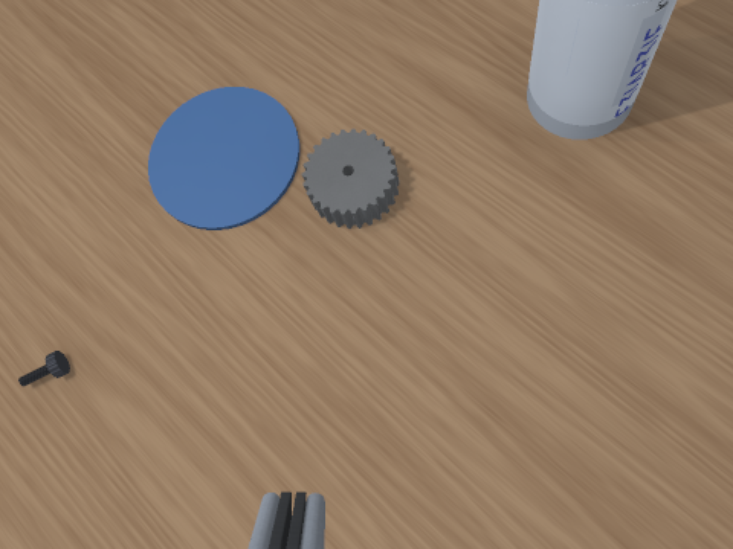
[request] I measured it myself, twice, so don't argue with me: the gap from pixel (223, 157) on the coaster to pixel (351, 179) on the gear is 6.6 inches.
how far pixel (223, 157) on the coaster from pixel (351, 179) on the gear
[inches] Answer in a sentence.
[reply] It comes to 6.6 inches.
